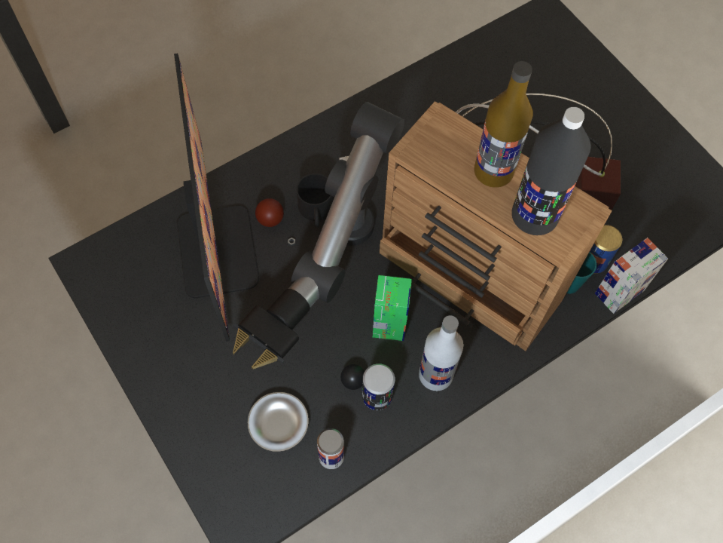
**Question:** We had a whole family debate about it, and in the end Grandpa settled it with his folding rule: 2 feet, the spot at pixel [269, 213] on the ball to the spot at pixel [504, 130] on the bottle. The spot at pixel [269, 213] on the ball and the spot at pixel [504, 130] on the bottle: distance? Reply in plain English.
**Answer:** The direct distance between the spot at pixel [269, 213] on the ball and the spot at pixel [504, 130] on the bottle works out to 2 feet.

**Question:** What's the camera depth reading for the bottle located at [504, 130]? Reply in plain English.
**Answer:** Seen from the camera, the bottle located at [504, 130] lies at a depth of 4.1 feet.

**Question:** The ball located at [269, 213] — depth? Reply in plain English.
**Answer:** Relative to the camera, the ball located at [269, 213] sits at a depth of 5.6 feet.

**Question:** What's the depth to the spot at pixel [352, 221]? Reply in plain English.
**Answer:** The distance from the camera to the spot at pixel [352, 221] is 5.2 feet.

